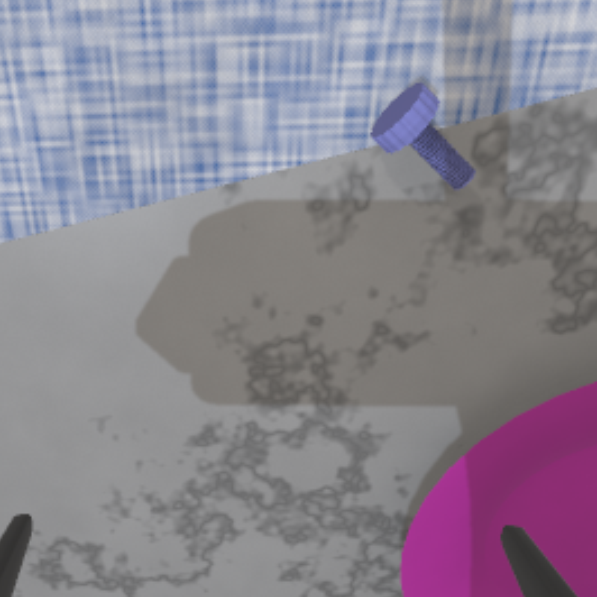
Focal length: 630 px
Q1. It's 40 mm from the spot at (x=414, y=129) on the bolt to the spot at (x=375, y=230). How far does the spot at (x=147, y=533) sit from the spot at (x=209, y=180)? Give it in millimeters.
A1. 156 mm.

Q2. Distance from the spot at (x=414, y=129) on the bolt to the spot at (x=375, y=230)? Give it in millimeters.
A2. 40 mm.

